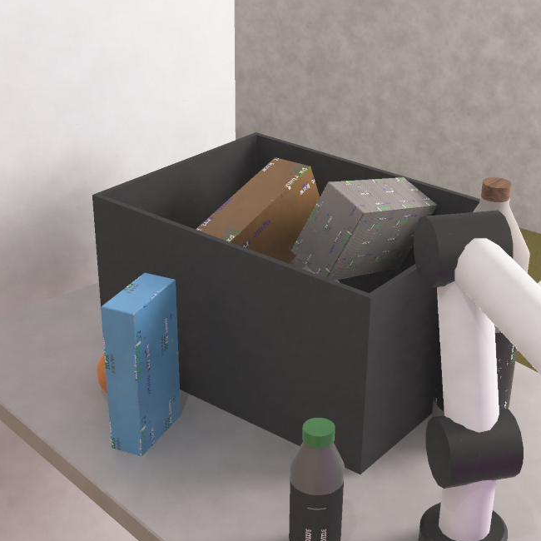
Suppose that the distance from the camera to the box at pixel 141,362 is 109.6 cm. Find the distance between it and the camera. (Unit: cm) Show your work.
Depth = 109.6 cm (given)
Answer: 109.6 cm
